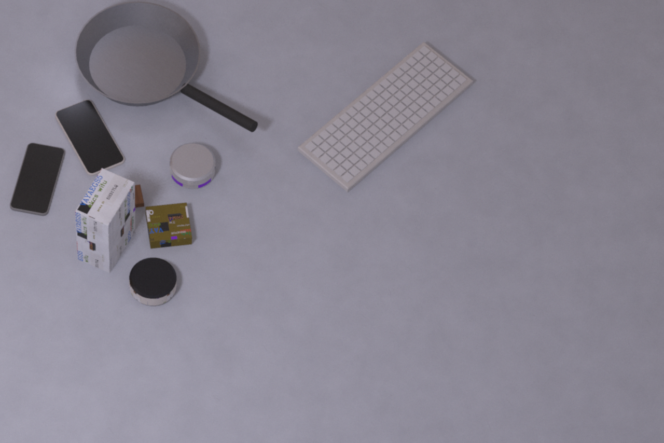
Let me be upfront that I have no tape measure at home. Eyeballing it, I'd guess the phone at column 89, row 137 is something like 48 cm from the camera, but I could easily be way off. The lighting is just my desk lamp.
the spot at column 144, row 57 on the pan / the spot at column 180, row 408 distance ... 75 cm
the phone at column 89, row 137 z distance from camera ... 383 cm
